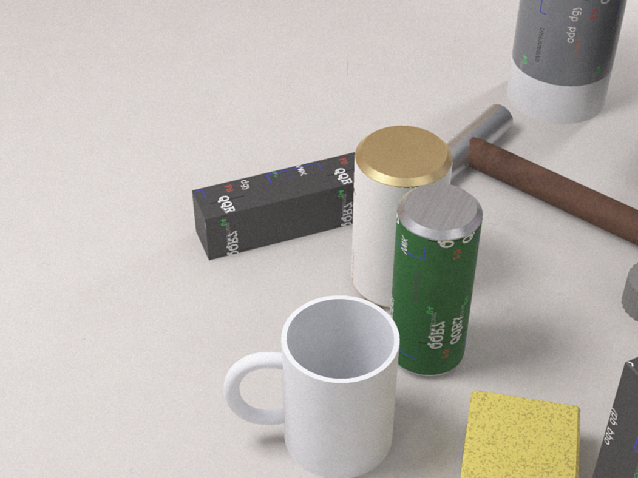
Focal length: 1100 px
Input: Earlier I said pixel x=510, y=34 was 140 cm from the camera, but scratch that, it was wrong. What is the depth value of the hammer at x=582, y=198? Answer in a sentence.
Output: It's 86.2 cm away.
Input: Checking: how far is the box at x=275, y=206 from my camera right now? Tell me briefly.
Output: Close to 83 cm.
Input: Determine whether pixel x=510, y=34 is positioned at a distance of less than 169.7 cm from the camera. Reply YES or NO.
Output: YES
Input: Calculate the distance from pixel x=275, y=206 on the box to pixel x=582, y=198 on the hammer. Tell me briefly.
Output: roughly 24 cm
